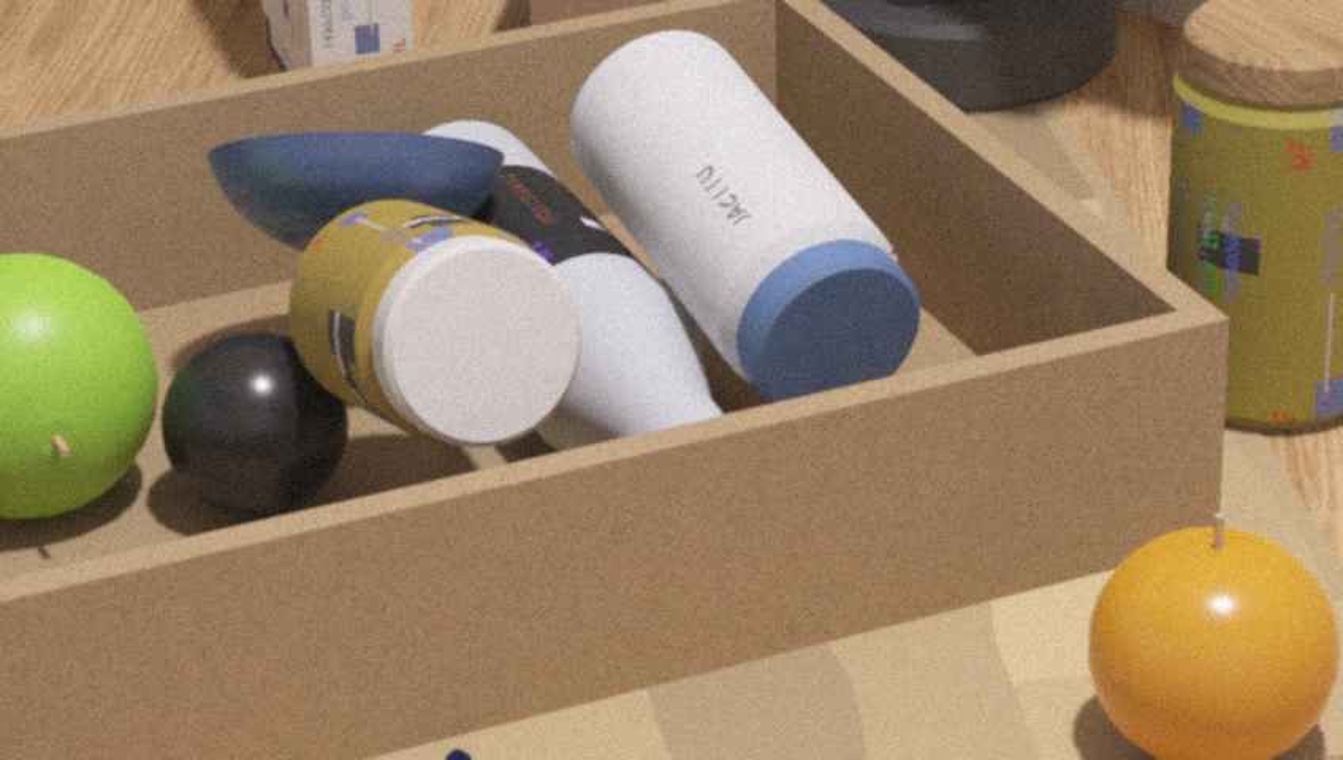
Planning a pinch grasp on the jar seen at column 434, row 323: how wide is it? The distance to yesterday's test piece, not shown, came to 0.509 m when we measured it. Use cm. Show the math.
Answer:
Distance from the camera ≈ 105.1 cm
Edges: (386, 420), (484, 225)
Span in the image = sqrt((484 - 386)^2 + (420 - 225)^2) = 218 px
Focal length ≈ 3730 px
Real span = distance from the camera * span in the image / focal length = 105.1 * 218 / 3730 = 6.1 cm
